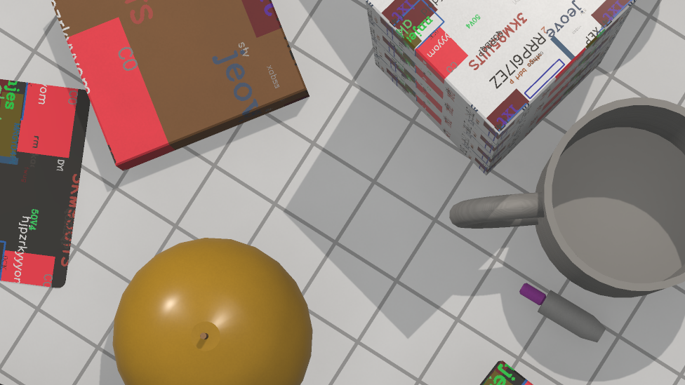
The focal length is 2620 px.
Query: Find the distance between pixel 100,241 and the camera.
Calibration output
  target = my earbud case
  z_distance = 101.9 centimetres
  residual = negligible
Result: 112 centimetres
